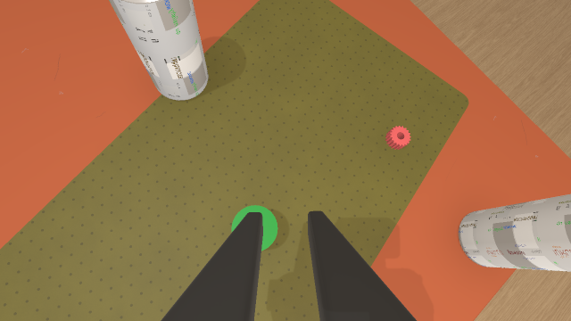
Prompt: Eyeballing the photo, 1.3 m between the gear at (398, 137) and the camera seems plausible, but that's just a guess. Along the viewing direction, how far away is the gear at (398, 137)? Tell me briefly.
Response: 0.328 m or so.

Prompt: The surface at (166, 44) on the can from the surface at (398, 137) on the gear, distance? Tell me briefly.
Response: Looks like 0.237 m.

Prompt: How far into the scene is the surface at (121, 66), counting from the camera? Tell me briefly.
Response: Depth: 0.315 m.

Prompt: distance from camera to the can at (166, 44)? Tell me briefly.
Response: Somewhere near 0.226 m.

